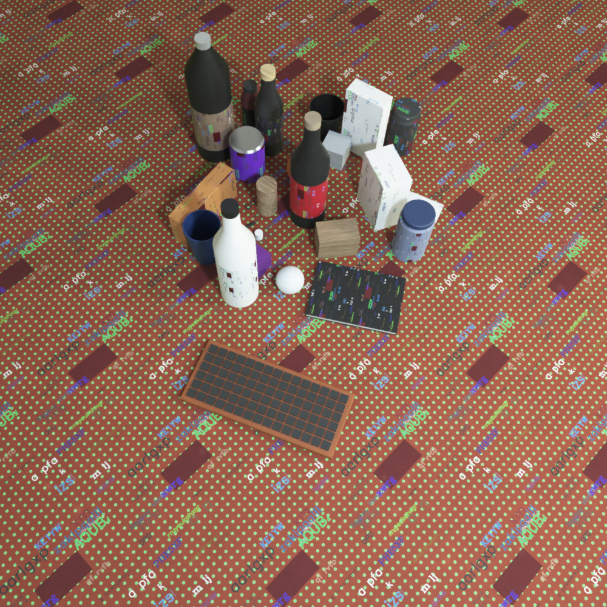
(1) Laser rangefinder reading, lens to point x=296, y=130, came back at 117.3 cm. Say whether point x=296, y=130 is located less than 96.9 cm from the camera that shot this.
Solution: No.
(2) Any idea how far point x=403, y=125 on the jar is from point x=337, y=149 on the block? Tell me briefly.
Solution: Straight line: 11.2 cm.
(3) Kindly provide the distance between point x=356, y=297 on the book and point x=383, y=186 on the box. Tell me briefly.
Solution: Straight line: 17 cm.
